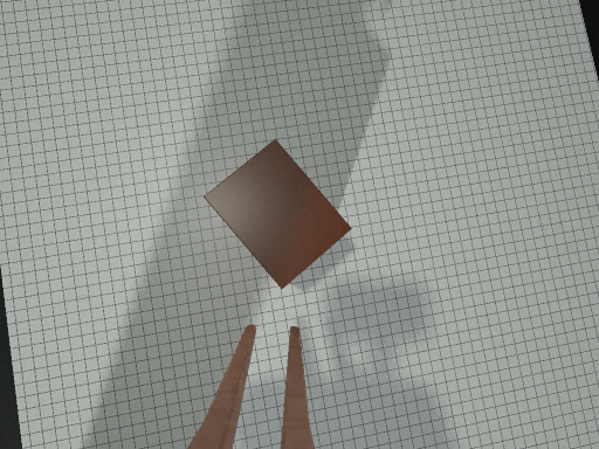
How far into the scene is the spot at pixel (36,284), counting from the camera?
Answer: 0.239m
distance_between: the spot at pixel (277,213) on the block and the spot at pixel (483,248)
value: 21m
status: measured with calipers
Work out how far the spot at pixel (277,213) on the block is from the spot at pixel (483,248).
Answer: About 0.185m, going by the photo. Is 21m a typo?
